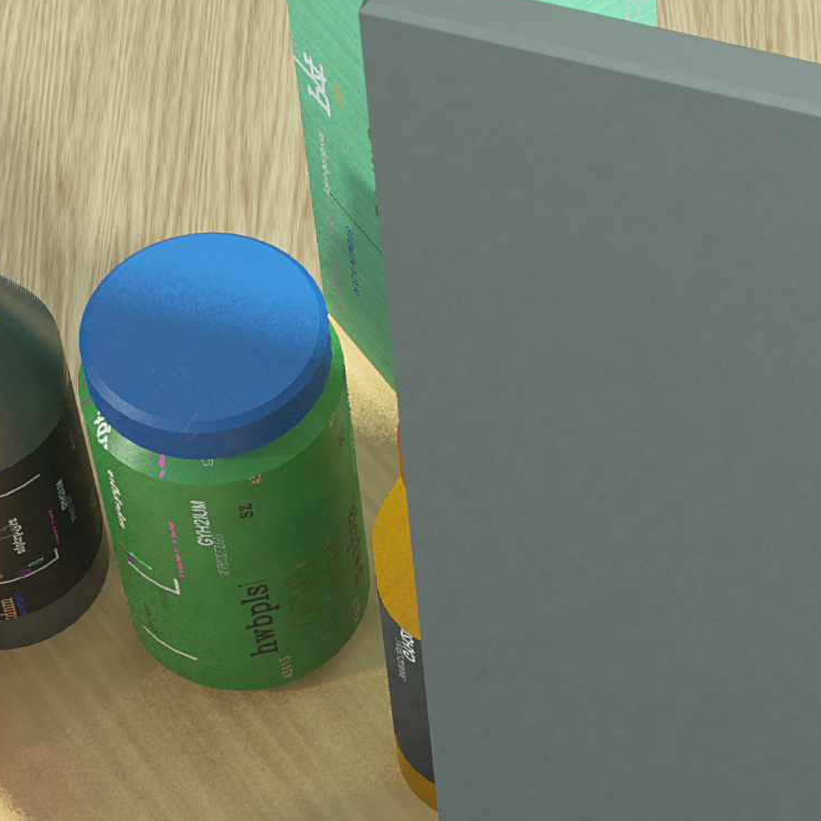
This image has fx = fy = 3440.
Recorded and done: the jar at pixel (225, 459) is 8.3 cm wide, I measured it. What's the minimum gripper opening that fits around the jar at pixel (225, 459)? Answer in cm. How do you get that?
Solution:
Actual size = 8.3 cm (as stated)
Answer: 8.3 cm
